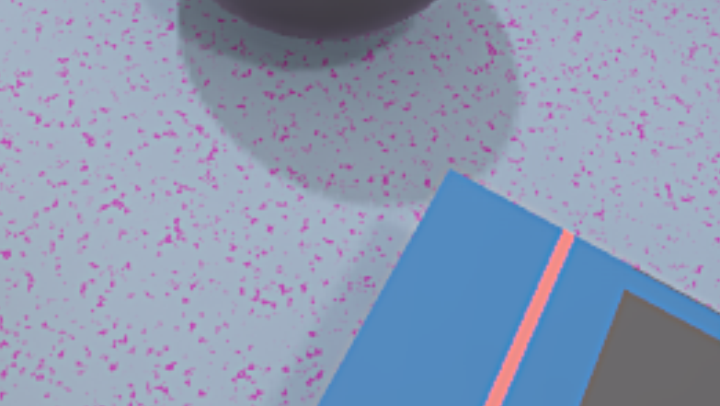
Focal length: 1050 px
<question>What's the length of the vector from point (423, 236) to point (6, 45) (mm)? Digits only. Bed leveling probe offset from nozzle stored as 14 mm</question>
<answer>96</answer>
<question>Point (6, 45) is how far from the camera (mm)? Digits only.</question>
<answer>205</answer>
